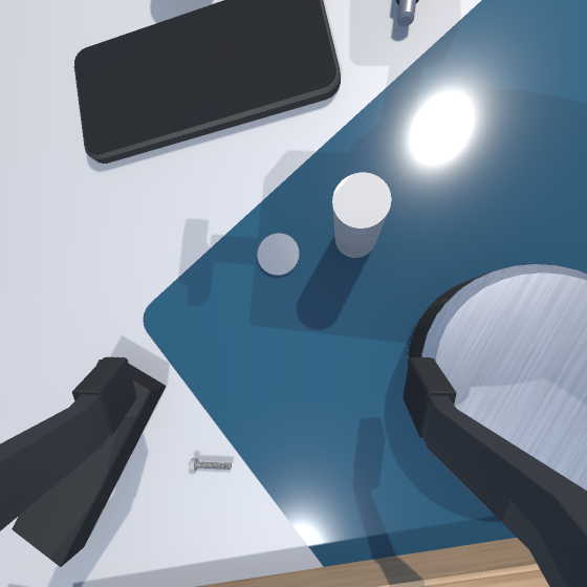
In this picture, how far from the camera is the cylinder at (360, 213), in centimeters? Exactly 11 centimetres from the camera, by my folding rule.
11 centimetres
